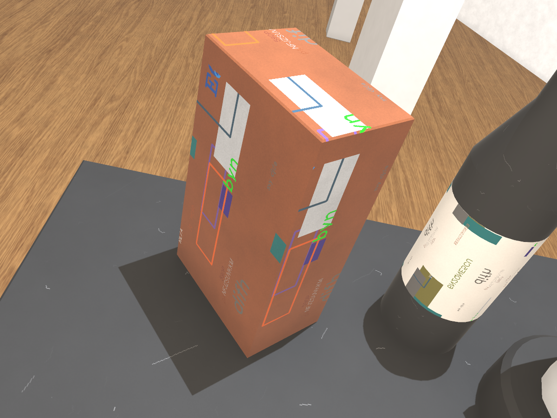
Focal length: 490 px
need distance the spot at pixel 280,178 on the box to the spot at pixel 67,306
16.9 centimeters.

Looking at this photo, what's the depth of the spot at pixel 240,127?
23.7 centimeters.

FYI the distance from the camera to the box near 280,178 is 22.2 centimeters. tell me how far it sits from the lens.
22.2 centimeters.

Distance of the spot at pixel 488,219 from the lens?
25.8 centimeters.

